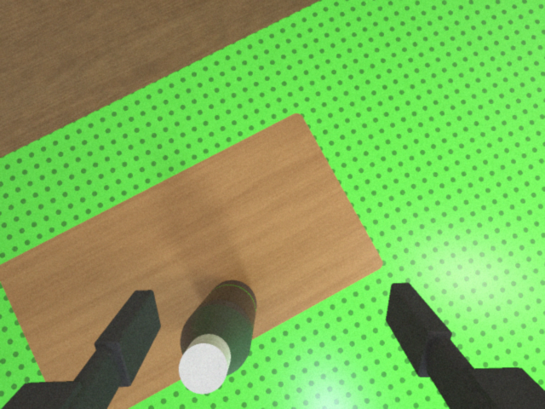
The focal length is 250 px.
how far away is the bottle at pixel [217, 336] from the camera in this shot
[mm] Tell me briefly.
Roughly 167 mm.
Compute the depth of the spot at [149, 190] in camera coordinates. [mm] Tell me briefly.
I'd estimate 281 mm.
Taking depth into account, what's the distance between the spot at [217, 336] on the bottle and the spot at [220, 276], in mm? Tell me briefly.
Roughly 110 mm.
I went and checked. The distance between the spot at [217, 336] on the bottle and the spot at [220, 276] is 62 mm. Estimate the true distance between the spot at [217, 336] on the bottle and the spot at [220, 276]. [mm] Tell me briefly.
The stated value is 62 mm.
